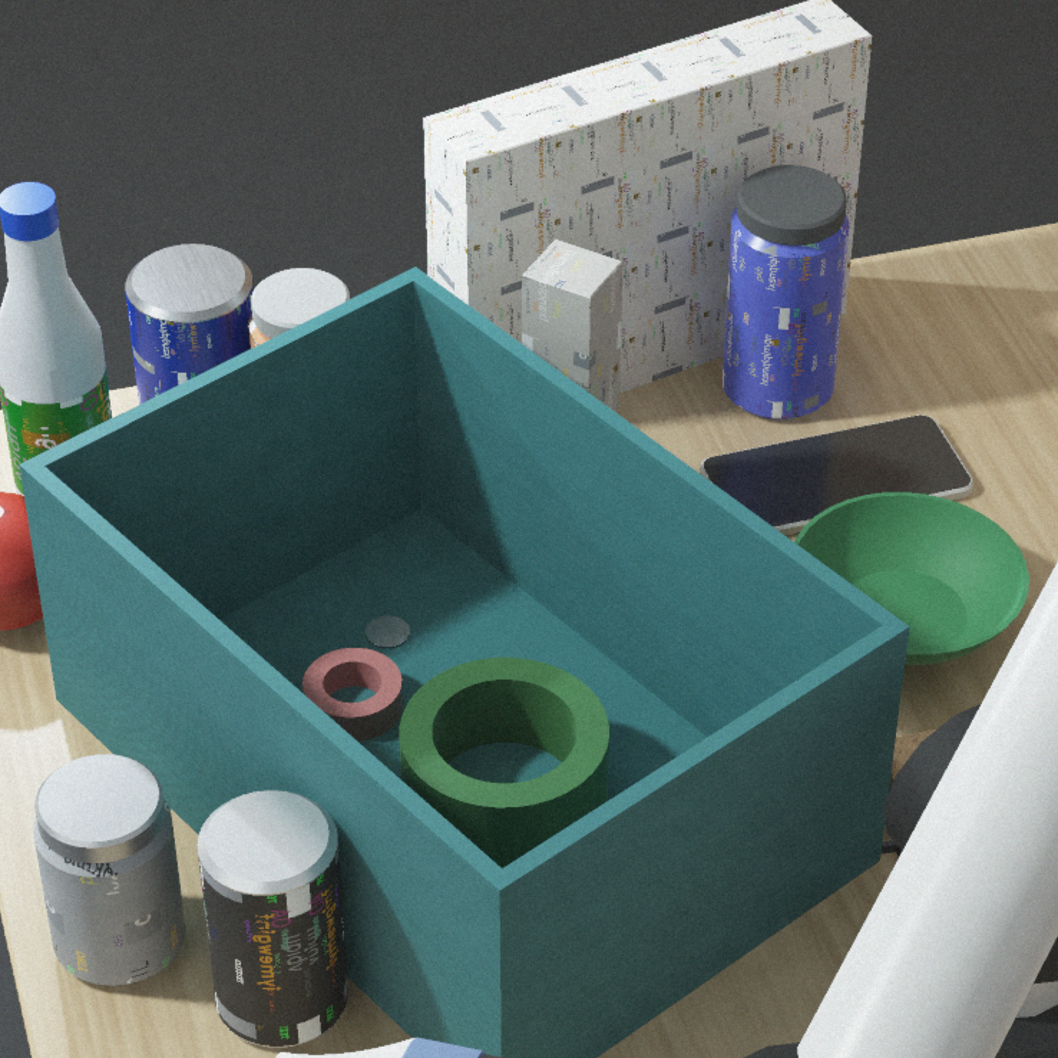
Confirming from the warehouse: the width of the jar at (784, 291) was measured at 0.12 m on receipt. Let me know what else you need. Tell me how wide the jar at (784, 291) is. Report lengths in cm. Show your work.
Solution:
Actual size ~ 12.0 cm (as stated)
Answer: 12.0 cm
